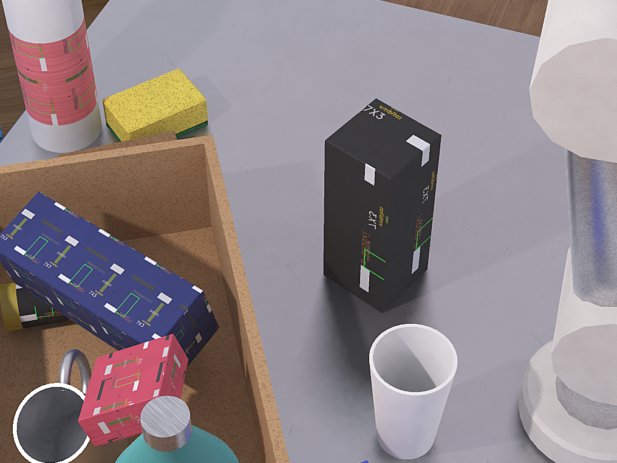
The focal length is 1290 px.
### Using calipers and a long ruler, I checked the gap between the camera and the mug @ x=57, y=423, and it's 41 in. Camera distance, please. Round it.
41 in

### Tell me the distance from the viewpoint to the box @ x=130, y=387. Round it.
37 in

